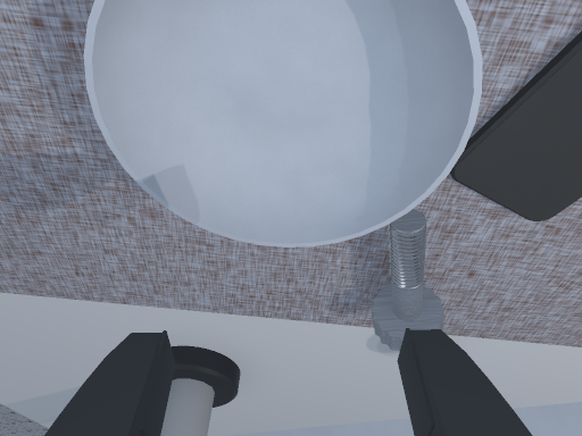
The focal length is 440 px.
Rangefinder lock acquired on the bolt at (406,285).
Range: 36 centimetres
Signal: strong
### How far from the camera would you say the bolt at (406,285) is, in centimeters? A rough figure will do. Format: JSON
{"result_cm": 36}

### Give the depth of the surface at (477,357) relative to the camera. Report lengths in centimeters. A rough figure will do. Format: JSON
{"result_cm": 52}

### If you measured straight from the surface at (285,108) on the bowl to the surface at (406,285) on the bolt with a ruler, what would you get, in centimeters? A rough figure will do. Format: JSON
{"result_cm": 17}

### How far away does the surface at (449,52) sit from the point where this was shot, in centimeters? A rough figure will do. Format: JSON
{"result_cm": 23}

